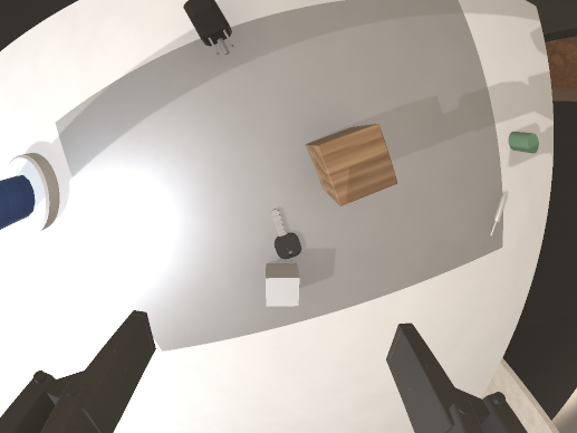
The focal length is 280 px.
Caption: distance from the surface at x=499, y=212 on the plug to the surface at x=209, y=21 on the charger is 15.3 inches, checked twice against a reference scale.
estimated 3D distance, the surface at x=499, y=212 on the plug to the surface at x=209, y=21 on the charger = 15.3 inches
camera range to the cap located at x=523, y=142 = 9.5 inches
